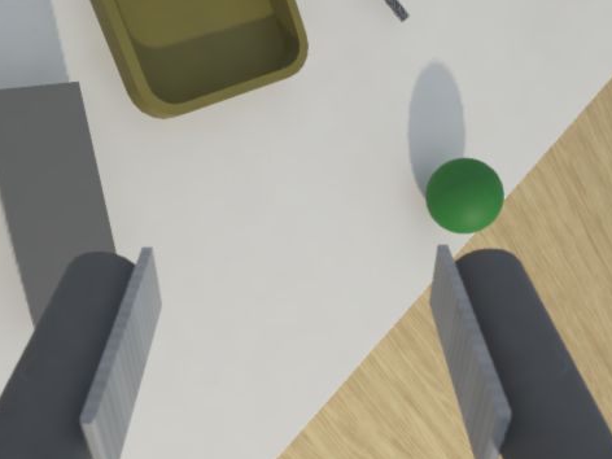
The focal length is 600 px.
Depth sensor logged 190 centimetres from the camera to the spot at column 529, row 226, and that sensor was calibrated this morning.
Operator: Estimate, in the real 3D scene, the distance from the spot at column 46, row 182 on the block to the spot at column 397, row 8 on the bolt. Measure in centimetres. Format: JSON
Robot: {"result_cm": 31.9}
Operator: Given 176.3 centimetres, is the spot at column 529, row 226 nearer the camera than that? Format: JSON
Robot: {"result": false}
